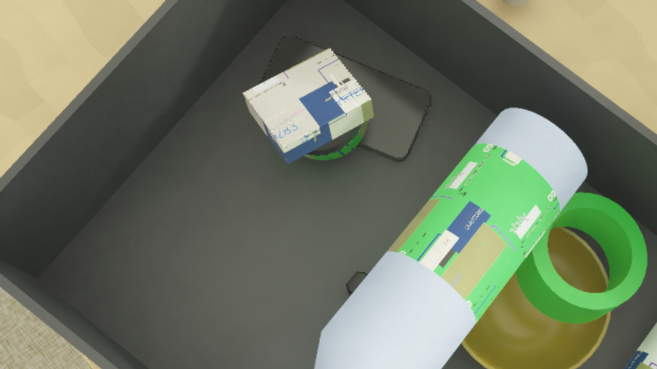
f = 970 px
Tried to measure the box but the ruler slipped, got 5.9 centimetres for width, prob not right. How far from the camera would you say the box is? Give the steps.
True size ≈ 9.0 cm
Edge pixels: (263, 129), (354, 79)
Apparent size = √((354 − 263)² + (129 − 79)²) = 104 px
Distance = focal length × true size ÷ apparent size = 970 × 9.0 ÷ 104 = 83.9 cm
